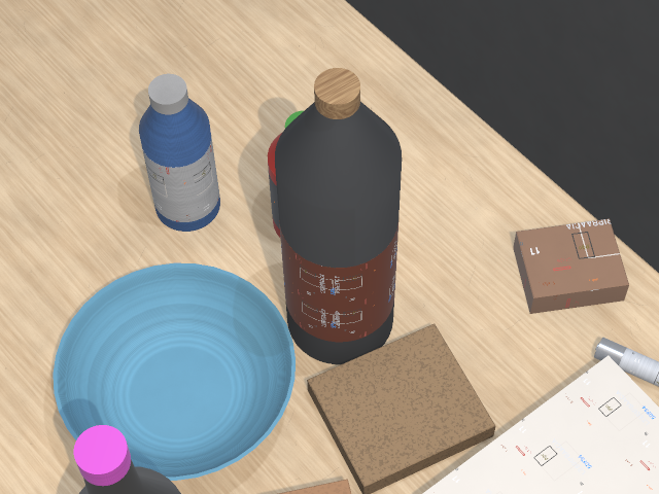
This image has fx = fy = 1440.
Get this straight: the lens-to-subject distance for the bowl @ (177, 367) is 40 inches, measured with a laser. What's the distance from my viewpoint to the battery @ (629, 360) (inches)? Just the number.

39.4

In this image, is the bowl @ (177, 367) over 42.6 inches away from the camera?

no

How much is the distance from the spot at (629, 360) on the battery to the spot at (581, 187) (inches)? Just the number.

19.7

